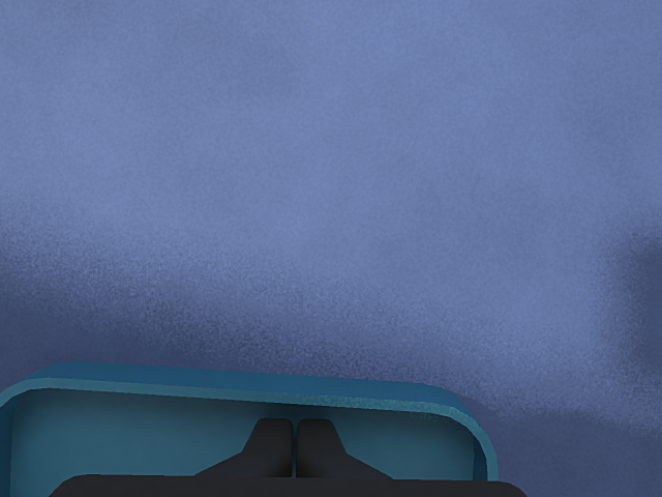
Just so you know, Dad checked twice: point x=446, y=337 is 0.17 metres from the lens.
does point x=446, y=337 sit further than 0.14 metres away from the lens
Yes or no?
Yes
